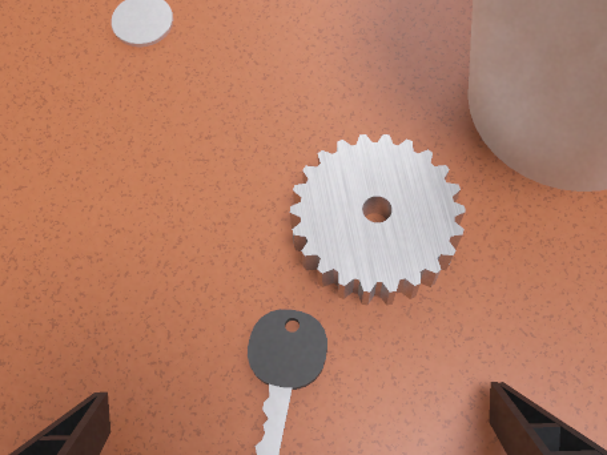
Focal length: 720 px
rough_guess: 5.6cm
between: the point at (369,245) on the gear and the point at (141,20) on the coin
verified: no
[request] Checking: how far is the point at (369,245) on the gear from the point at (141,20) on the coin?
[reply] 11.1cm
